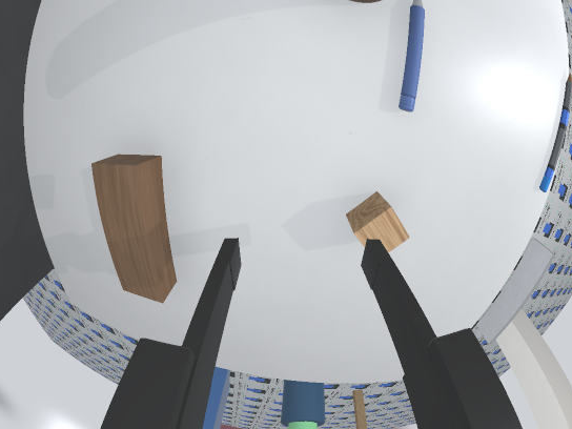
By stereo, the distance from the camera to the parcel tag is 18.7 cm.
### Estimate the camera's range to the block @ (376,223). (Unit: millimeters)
122

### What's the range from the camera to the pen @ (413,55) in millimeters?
95

